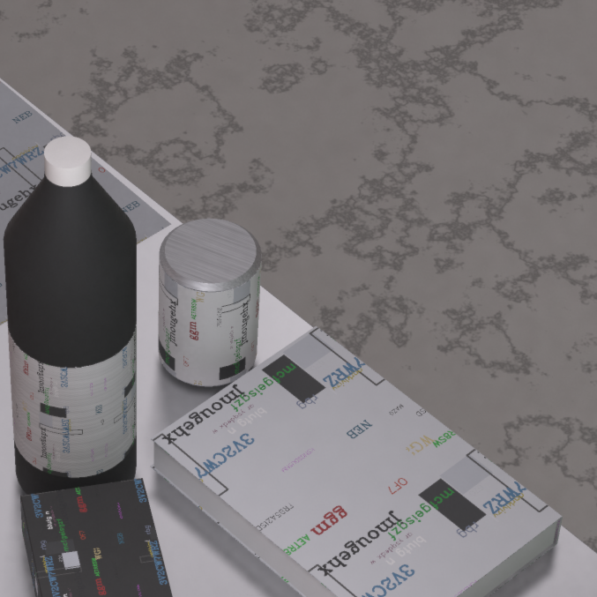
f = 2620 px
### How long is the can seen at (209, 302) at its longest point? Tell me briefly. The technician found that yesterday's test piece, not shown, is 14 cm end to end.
The longest visible dimension of the can seen at (209, 302) is 13 cm.

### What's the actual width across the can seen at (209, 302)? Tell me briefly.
The can seen at (209, 302) has a width of 7 cm.

